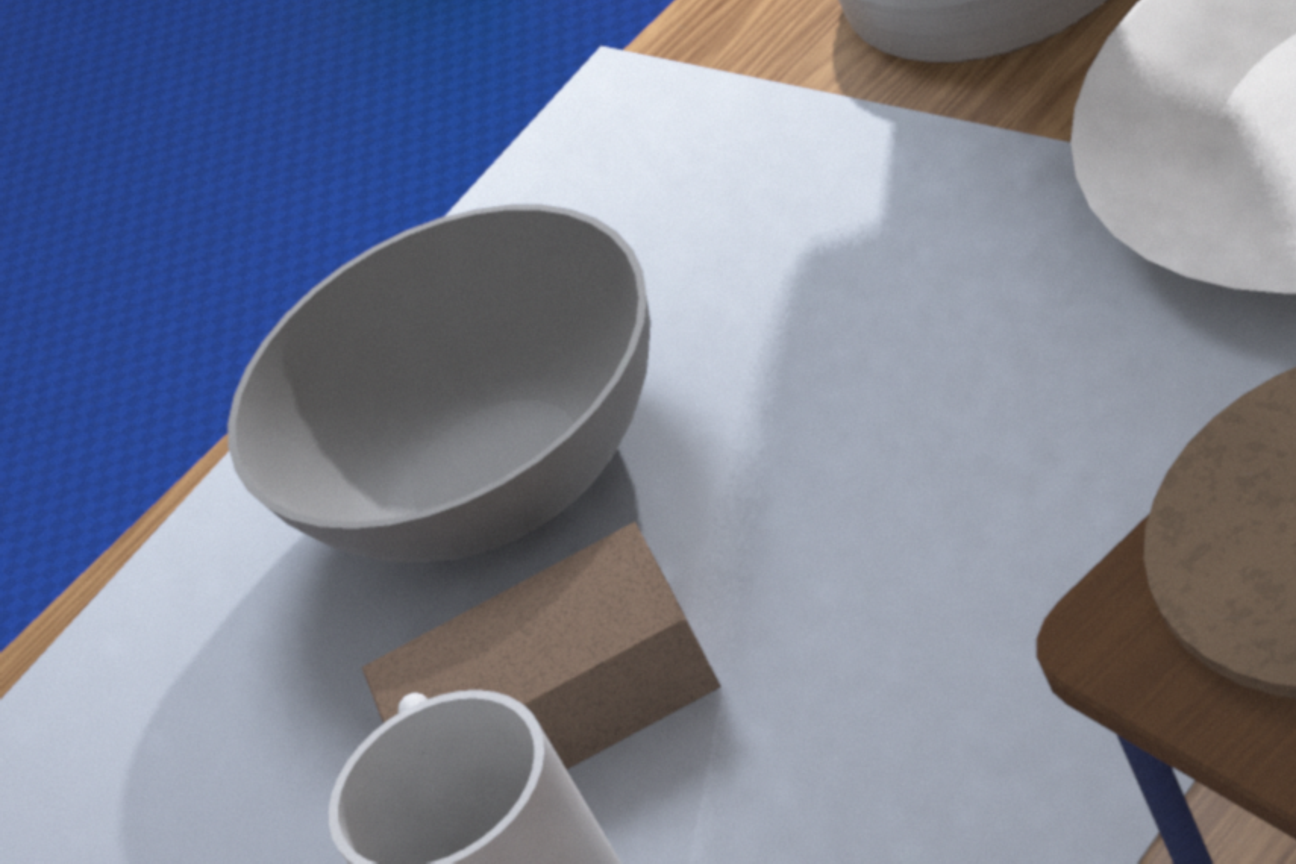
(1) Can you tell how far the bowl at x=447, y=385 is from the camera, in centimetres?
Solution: Around 133.1 cm
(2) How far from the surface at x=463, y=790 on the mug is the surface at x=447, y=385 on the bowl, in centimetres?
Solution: Around 26.5 cm
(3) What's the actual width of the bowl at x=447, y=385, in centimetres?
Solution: Around 15.5 cm
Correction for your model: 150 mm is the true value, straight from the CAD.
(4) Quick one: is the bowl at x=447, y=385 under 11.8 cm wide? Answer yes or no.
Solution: No
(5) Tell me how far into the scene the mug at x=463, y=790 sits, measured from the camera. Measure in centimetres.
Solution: Around 106 cm
